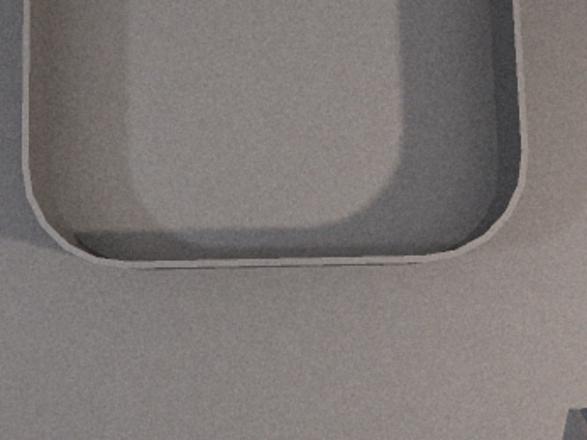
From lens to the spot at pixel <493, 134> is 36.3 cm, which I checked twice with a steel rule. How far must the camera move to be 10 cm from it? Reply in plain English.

Going by the figure you gave, it's 26.3 cm.

